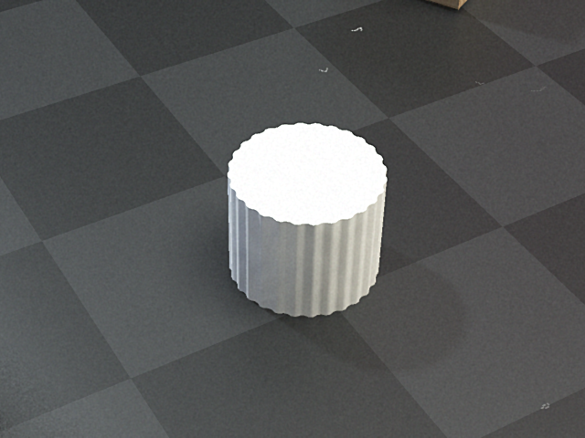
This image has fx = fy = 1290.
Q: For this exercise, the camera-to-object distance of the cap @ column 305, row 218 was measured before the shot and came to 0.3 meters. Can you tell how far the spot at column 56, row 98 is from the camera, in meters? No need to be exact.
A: 0.38 meters
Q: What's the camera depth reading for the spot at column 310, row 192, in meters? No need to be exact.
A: 0.31 meters
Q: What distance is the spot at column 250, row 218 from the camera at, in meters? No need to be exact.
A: 0.3 meters
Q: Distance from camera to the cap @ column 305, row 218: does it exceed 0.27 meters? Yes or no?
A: yes
